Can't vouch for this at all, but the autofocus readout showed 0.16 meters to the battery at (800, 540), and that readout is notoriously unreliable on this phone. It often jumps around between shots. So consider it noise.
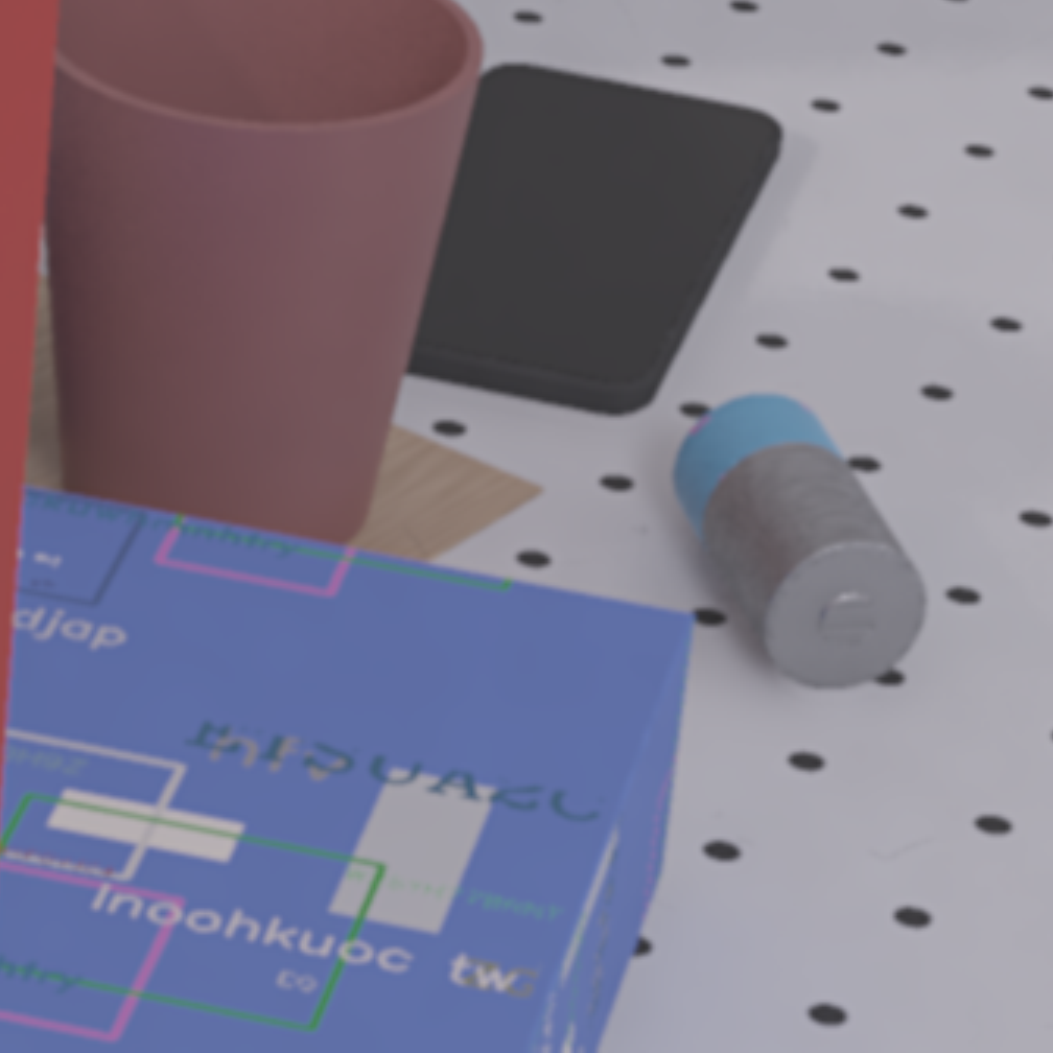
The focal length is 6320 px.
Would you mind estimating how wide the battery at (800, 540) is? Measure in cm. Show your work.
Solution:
Distance from the camera: about 122.6 cm
Edge pixels: (731, 584), (867, 496)
Span in the image = sqrt((867 - 731)^2 + (584 - 496)^2) = 162 px
Real span = distance from the camera * span in the image / focal length = 122.6 * 162 / 6320 = 3.1 cm
